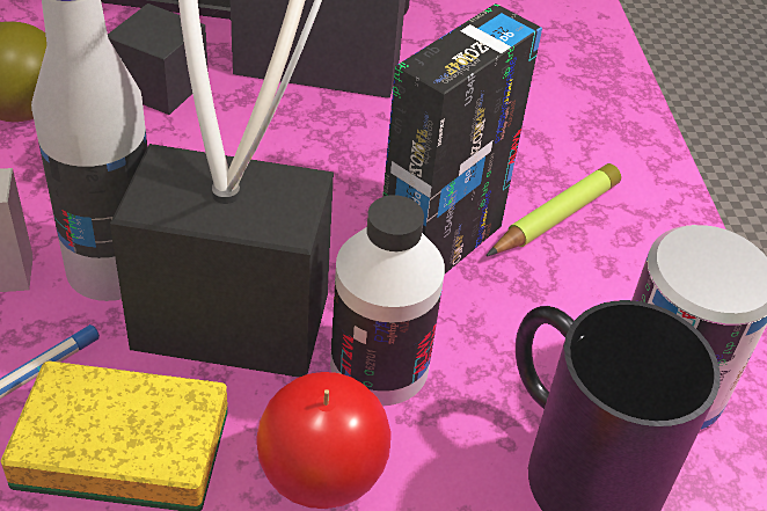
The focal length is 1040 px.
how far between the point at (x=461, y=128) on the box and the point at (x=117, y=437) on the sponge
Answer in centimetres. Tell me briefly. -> About 25.7 cm apart.
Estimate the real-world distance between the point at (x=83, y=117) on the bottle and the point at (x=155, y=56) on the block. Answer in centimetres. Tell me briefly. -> About 20.9 cm.
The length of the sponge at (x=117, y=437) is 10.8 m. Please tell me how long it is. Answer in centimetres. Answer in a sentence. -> About 10.8 cm, going by the photo. Is 10.8 m a typo?
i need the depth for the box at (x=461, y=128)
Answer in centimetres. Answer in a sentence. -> The box at (x=461, y=128) sits about 60.8 cm away.
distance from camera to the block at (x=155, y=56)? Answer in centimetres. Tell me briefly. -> Estimated at 76.4 cm.
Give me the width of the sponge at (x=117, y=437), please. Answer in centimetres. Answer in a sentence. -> That'd be about 7.1 cm.
